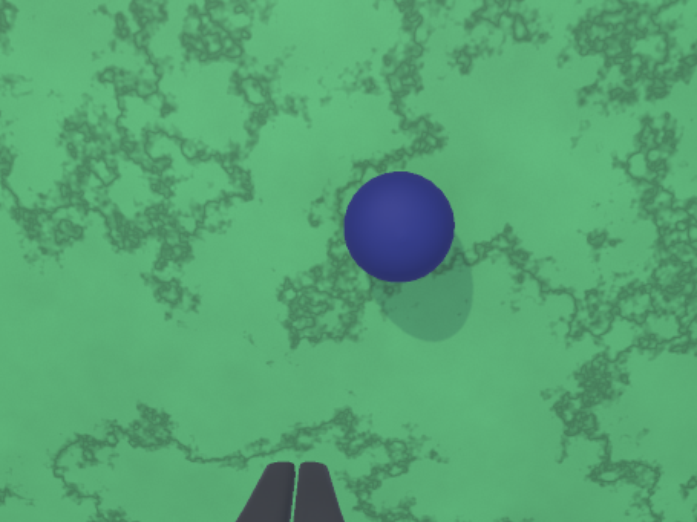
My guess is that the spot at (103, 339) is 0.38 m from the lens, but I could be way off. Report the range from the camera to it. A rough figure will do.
0.29 m
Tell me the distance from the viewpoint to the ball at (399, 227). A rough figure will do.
0.24 m
